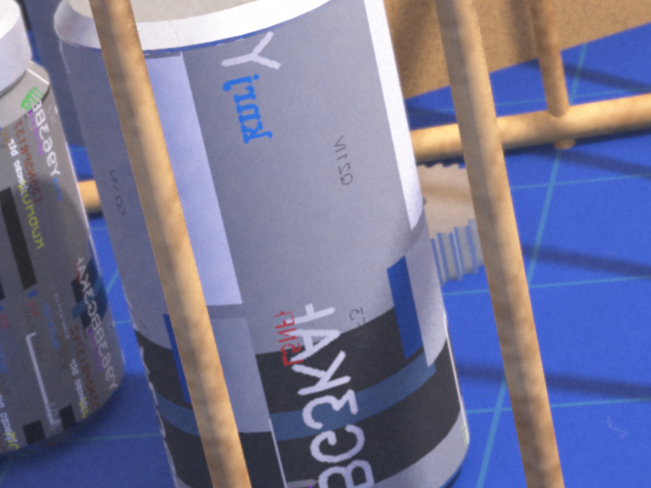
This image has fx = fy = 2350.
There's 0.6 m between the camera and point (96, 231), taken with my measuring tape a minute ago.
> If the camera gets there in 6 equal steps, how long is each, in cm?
10 cm
